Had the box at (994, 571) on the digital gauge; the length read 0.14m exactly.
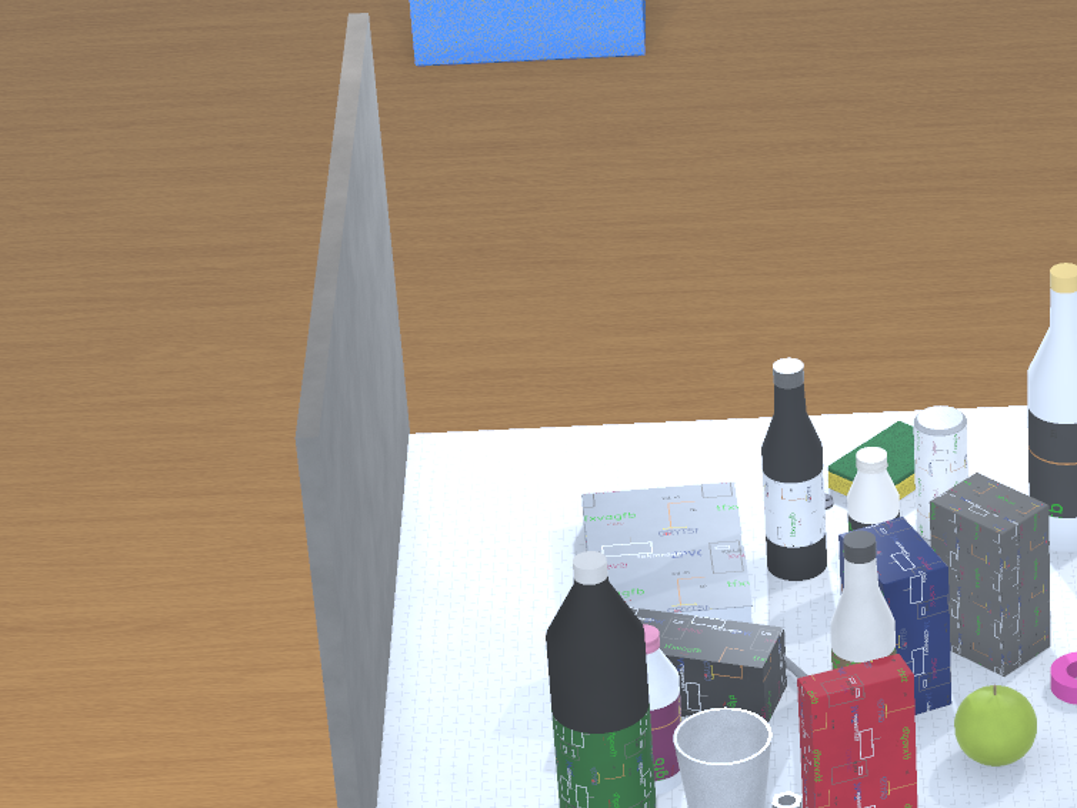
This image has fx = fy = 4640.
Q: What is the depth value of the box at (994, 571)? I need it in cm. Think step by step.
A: Actual size ≈ 14.0 cm (from the question)
Edges: (989, 478), (989, 668)
Size in the image = 668 - 478 = 190 px
Distance = focal length × actual size / size in the image = 4640 × 14.0 / 190 = 341.9 cm
